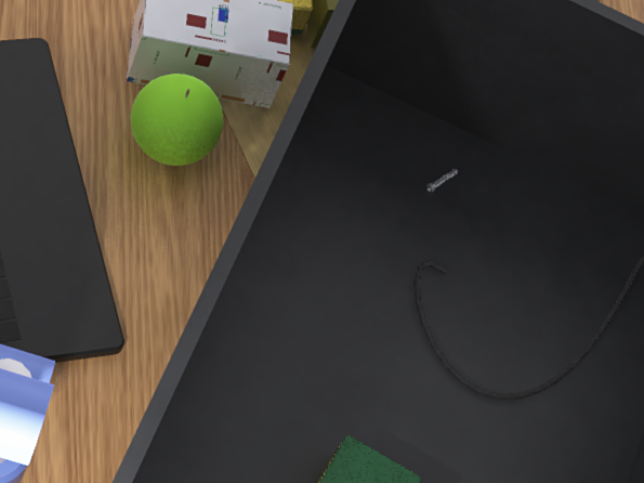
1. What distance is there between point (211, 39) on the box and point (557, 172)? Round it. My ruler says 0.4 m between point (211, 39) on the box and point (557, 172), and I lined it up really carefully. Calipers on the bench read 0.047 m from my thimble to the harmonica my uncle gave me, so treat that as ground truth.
0.4 m
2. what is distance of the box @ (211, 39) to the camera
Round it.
approx. 2.2 m
